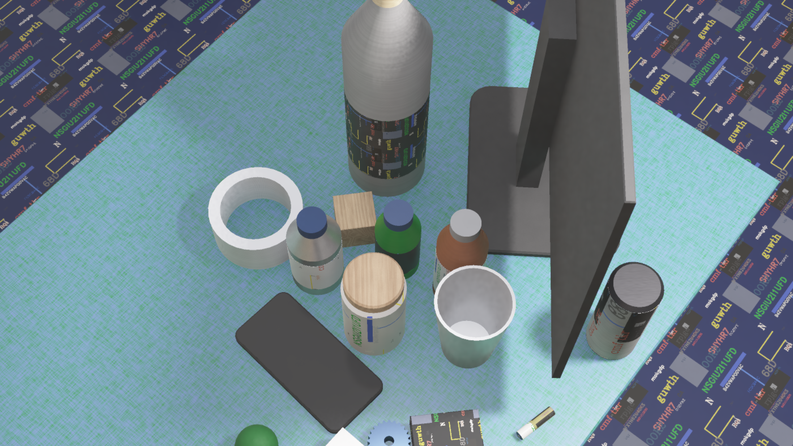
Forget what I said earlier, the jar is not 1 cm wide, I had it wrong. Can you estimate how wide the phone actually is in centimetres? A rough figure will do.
Approx. 7 cm.
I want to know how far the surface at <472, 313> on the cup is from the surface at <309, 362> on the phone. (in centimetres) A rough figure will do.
Approx. 18 cm.
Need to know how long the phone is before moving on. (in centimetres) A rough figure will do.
Approx. 15 cm.
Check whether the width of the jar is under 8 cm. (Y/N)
Y.
